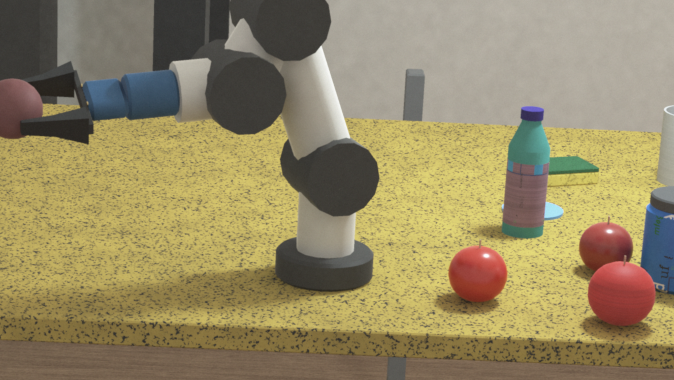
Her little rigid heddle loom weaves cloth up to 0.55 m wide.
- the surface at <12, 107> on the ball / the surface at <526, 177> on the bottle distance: 0.72 m.
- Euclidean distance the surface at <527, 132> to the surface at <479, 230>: 0.15 m.
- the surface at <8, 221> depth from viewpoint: 2.27 m.
